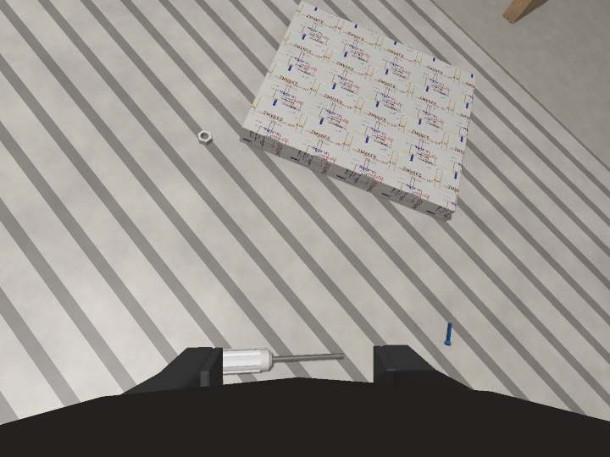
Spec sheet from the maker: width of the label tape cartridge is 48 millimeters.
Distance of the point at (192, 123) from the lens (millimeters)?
453 millimeters
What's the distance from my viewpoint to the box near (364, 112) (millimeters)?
478 millimeters
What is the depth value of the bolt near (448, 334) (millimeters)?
421 millimeters
